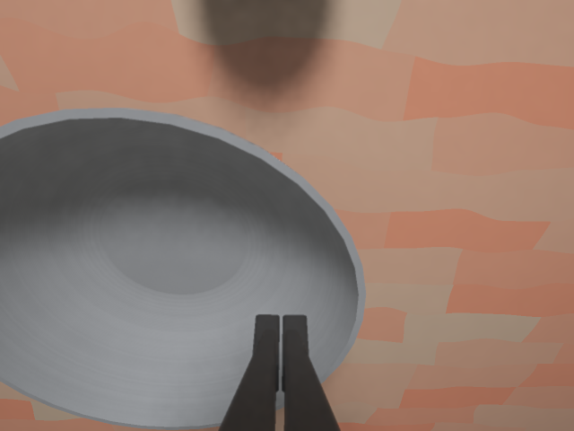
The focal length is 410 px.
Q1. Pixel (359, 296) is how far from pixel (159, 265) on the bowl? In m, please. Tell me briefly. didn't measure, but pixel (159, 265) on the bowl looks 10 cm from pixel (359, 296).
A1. It comes to 0.108 m.

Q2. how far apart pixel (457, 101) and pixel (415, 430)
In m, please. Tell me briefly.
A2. Straight line: 0.264 m.

